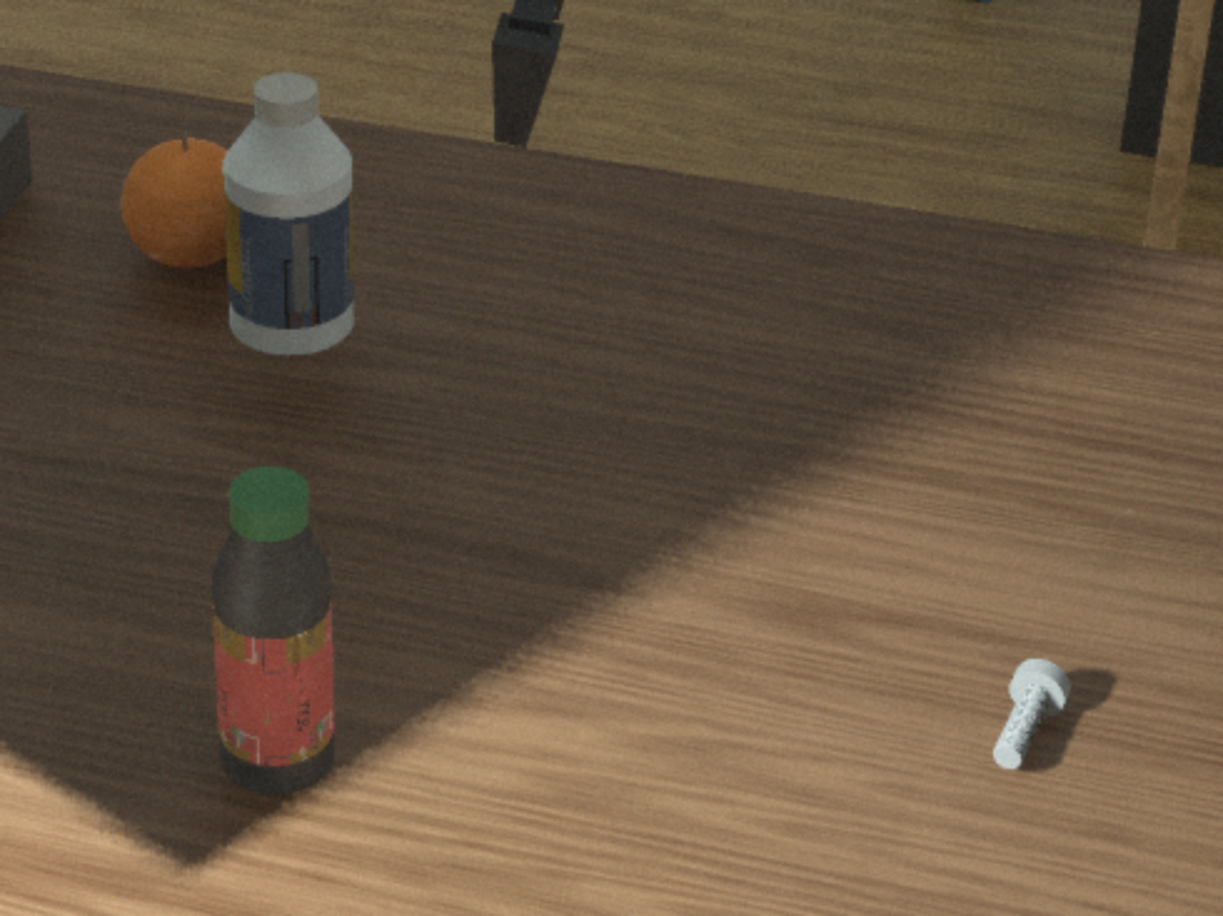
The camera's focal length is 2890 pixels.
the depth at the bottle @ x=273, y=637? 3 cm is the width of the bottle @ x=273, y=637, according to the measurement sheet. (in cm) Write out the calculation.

True size ≈ 3.0 cm, as given
Edge pixels: (216, 631), (330, 628)
Size in the image = √((330 - 216)² + (631 - 628)²) = 114 px
Distance = focal length × true size / size in the image = 2890 × 3.0 / 114 = 76.1 cm
